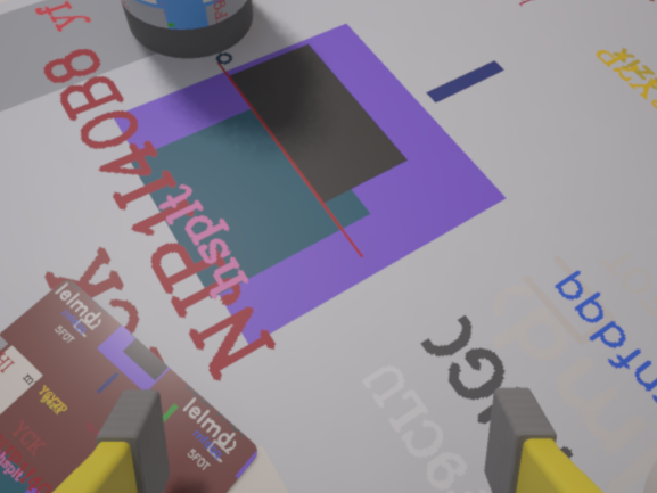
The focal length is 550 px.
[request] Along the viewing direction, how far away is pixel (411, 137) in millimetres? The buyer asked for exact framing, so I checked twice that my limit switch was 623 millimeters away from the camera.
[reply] 221 millimeters
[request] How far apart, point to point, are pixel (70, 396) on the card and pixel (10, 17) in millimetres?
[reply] 173 millimeters
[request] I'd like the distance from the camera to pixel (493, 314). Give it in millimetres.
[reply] 186 millimeters
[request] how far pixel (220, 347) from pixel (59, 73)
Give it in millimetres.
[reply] 137 millimeters
